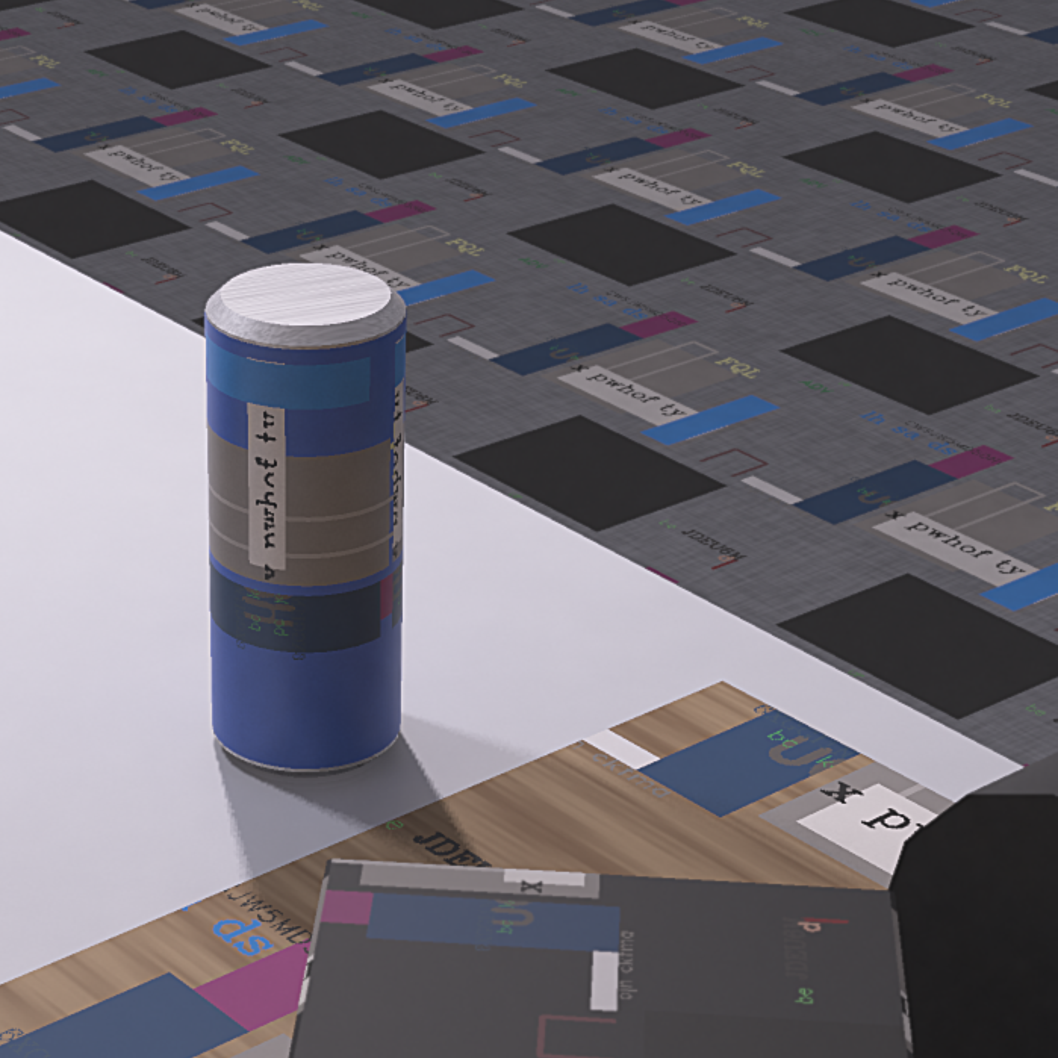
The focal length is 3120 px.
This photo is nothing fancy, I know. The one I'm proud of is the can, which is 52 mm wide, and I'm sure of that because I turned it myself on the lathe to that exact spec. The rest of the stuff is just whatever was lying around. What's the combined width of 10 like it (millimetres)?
520 mm
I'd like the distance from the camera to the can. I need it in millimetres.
About 822 mm
